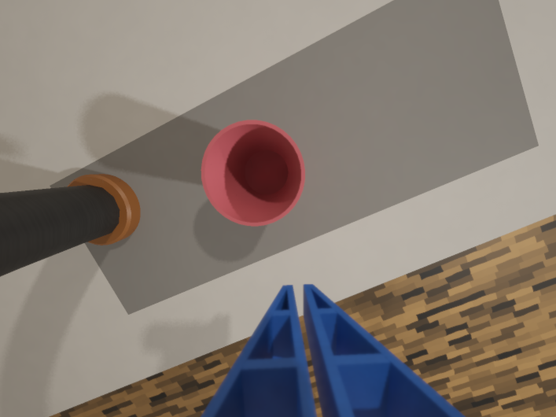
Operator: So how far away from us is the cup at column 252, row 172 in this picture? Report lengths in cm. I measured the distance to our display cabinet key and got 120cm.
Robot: Approximately 26.6 cm.
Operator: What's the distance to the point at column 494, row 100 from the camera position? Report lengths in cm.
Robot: Approximately 23.8 cm.
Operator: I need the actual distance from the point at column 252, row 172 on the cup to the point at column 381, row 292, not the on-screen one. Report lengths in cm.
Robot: Approximately 117.1 cm.
